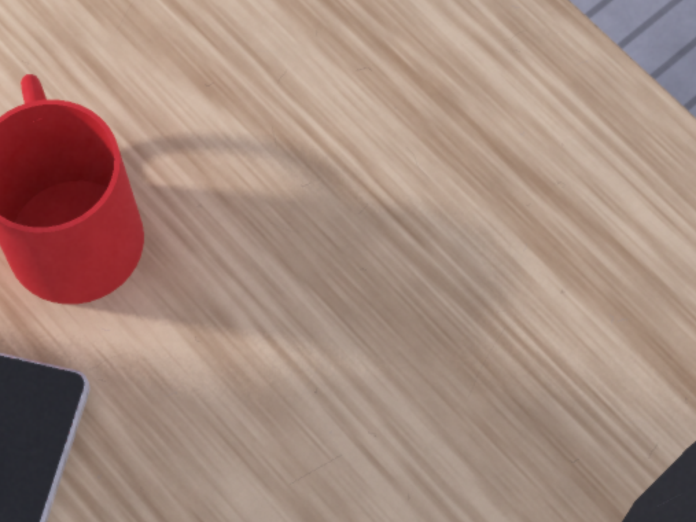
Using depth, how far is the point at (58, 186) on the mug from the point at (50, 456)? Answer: Approx. 6.5 in.
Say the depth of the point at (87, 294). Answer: Approx. 44.8 in.
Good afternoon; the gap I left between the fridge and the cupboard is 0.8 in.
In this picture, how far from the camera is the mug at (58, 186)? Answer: Approx. 46.2 in.
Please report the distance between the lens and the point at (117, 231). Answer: Approx. 43.3 in.
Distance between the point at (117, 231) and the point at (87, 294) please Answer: Approx. 2.1 in.
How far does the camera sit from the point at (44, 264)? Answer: Approx. 43.2 in.
